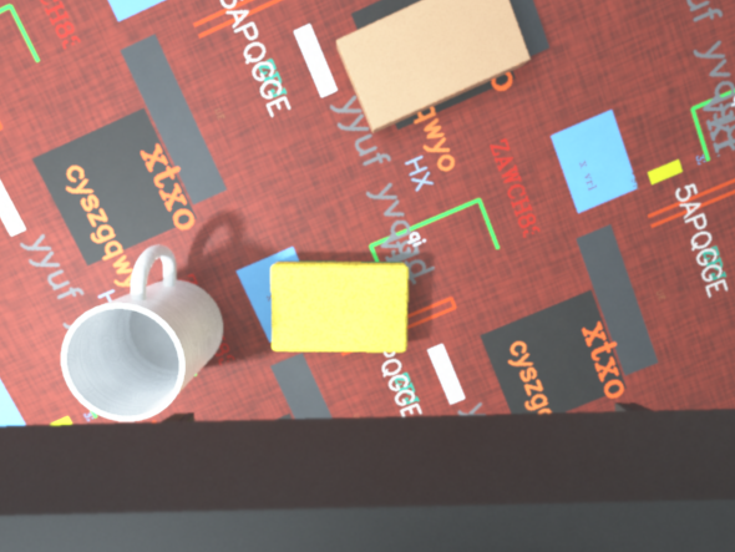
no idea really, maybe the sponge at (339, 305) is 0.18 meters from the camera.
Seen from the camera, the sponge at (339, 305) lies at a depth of 0.408 meters.
